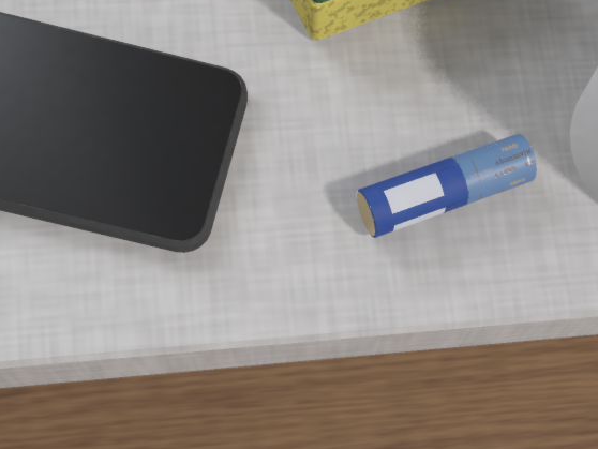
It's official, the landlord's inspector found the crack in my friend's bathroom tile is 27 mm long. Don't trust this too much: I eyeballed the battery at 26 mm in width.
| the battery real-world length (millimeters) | 67 |
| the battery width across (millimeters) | 18 |
